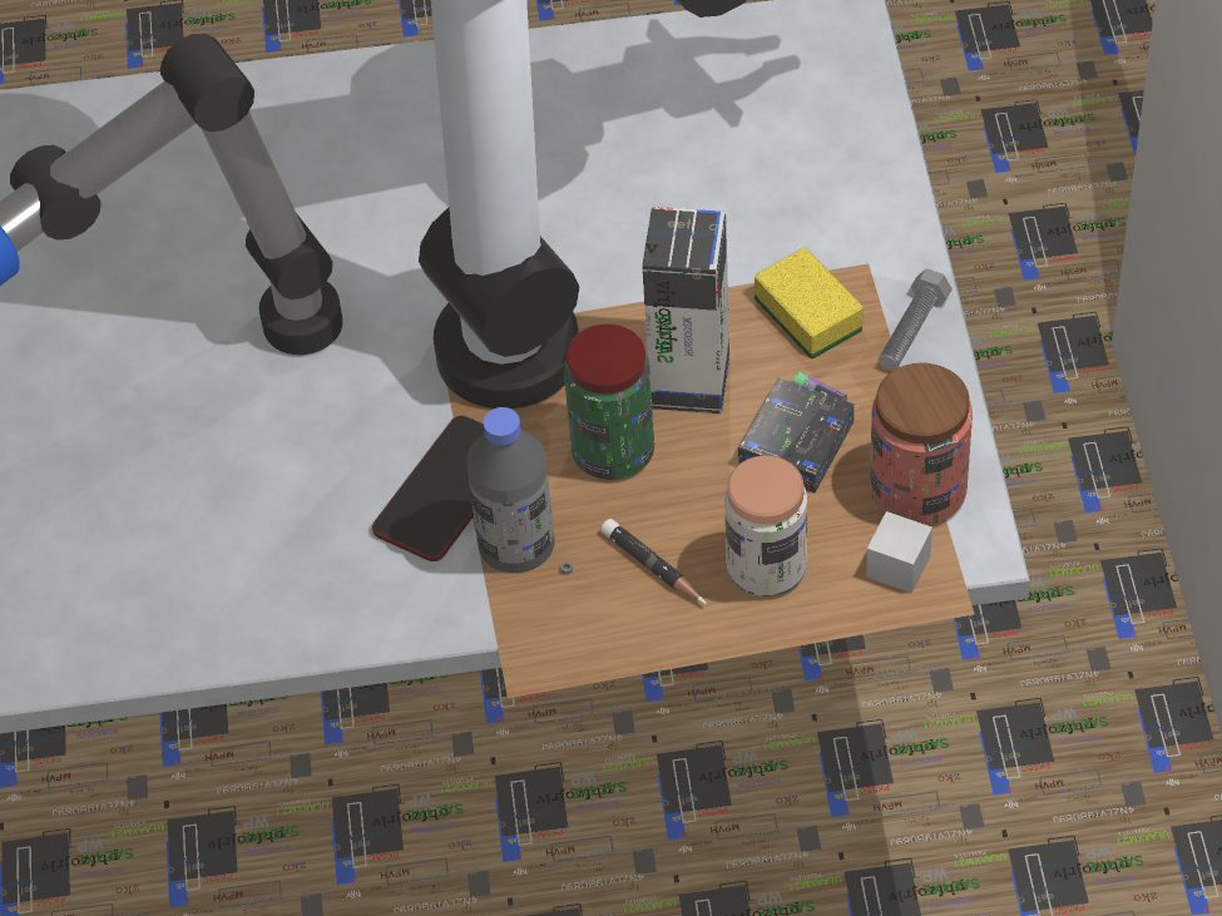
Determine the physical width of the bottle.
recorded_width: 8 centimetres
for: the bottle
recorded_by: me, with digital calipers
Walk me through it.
Physical size ≈ 8.0 cm (your figure)
Answer: 8.0 cm
